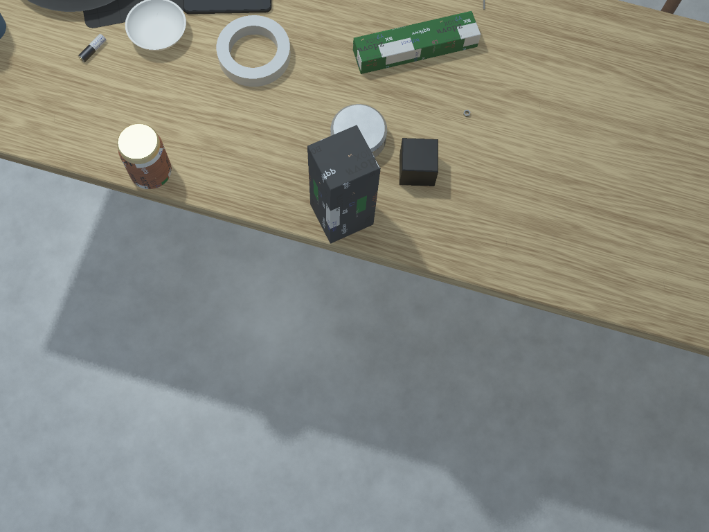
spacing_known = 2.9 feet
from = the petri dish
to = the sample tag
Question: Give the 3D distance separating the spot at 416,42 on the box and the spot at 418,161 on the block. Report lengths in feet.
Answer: approx 0.7 feet

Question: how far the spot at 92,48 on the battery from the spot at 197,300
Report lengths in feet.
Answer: 2.2 feet

